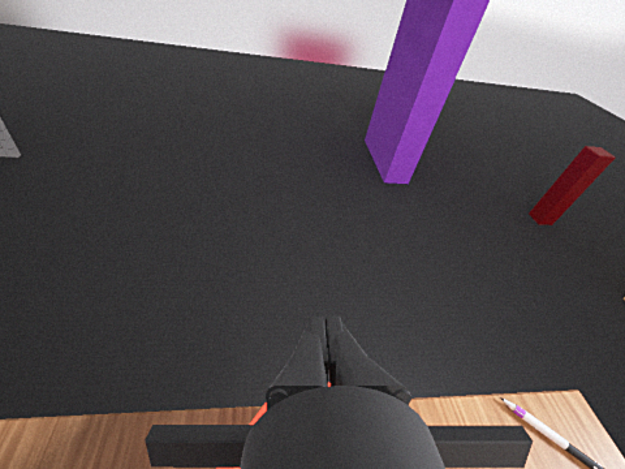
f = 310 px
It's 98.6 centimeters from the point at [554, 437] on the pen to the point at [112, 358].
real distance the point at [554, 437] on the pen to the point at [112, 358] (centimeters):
98.6
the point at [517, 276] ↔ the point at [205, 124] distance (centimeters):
181.5
